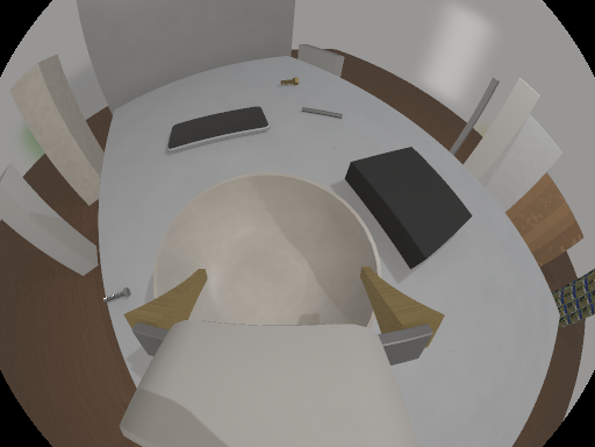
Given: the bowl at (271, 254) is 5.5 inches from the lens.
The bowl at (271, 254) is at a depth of 5.5 inches.
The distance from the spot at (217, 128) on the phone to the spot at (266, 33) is 14.5 inches.
